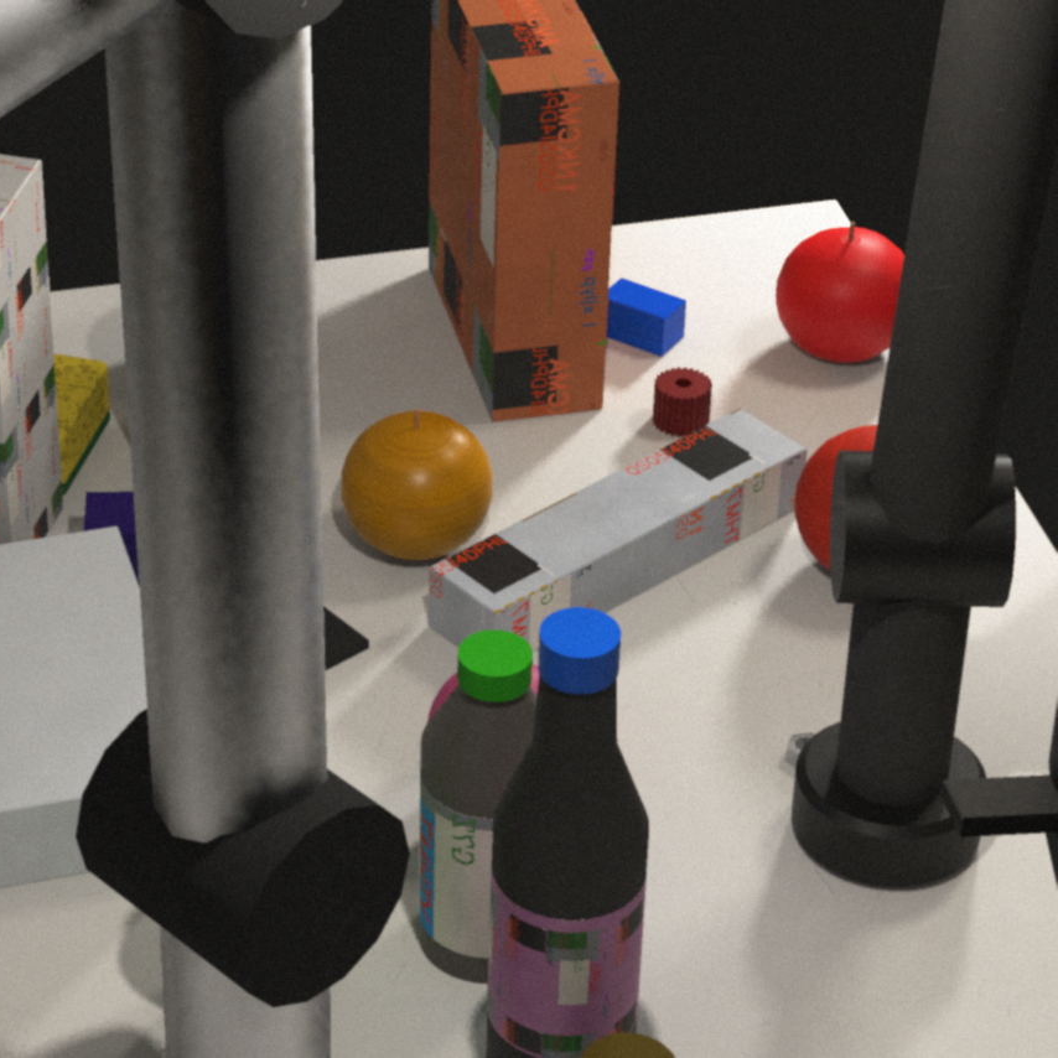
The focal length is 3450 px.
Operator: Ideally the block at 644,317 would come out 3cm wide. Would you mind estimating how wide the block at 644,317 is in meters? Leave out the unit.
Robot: 0.04
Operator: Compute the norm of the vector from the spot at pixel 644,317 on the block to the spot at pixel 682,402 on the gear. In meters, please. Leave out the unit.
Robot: 0.08
